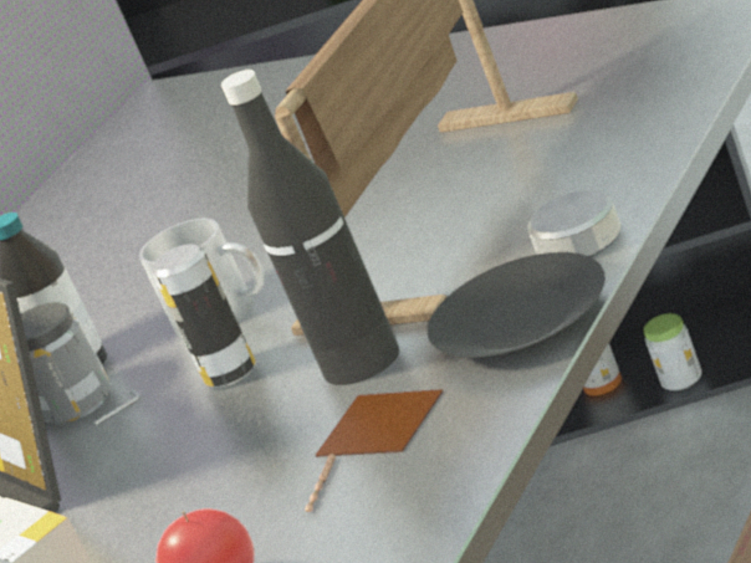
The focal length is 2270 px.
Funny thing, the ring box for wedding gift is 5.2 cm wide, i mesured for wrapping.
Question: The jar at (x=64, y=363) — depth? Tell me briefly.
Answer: Approximately 216 cm.

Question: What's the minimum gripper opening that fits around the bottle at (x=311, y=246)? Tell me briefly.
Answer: Probably around 7 cm.

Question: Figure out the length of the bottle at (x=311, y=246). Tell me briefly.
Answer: Estimated 31 cm.

